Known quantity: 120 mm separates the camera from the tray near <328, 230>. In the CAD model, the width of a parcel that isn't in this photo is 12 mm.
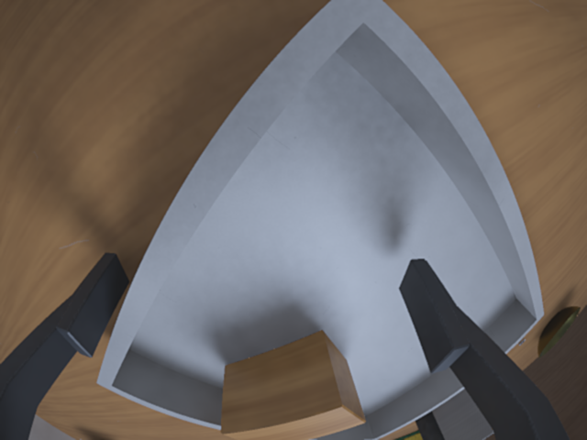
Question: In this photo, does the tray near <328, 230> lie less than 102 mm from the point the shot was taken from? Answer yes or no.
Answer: no

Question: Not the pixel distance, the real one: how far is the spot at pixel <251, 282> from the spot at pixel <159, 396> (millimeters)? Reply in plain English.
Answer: From the spot at pixel <251, 282> to the spot at pixel <159, 396> it is 121 mm.

